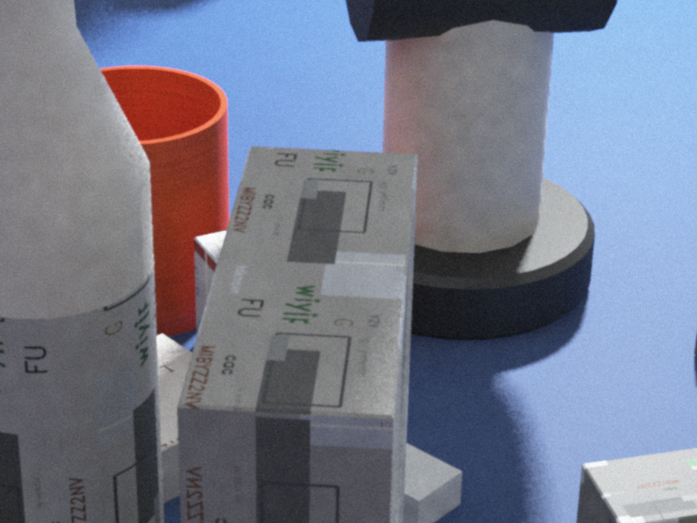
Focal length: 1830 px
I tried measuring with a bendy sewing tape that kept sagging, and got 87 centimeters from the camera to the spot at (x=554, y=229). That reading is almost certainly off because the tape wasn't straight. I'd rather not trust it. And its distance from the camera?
Looks like 91.5 centimeters.
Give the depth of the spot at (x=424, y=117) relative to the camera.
Approximately 86.5 centimeters.
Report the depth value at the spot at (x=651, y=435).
Looks like 81.9 centimeters.
